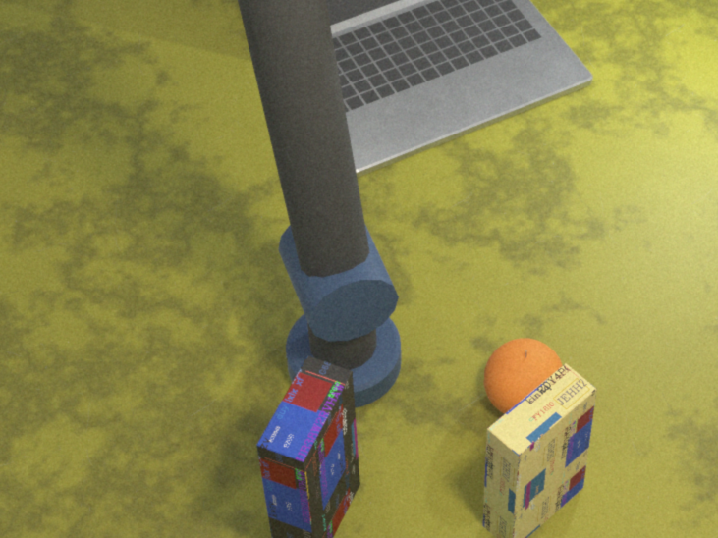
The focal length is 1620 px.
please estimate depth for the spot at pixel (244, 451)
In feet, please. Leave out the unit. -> 5.1
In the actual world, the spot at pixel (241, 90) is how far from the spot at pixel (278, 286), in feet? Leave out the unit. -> 0.9
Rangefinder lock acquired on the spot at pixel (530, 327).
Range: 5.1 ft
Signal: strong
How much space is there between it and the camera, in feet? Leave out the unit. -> 5.1
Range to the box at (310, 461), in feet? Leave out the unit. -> 4.2
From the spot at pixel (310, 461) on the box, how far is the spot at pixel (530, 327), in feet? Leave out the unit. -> 1.2
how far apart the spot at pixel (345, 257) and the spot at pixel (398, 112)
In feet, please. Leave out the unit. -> 1.3
